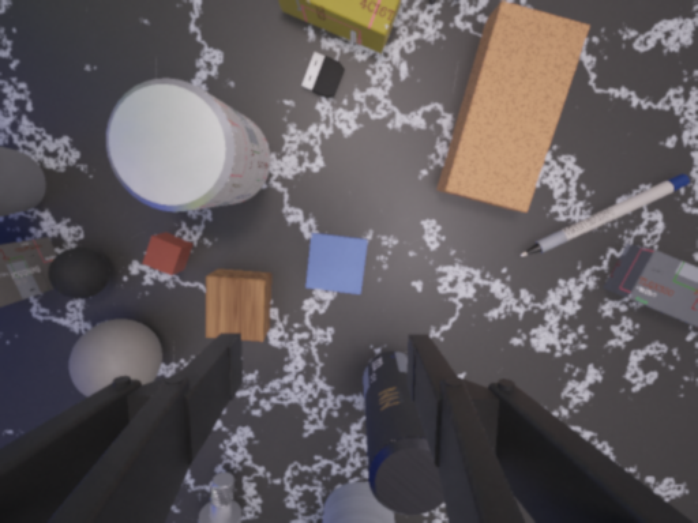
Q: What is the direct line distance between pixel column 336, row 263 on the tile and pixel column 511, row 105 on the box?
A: roughly 0.18 metres
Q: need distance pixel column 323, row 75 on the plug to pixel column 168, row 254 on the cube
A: roughly 0.188 metres
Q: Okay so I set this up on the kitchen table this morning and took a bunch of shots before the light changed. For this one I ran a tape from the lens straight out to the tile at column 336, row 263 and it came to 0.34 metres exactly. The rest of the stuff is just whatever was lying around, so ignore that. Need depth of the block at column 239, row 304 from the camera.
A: roughly 0.323 metres
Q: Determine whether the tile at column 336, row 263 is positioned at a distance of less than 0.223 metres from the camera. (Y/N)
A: N
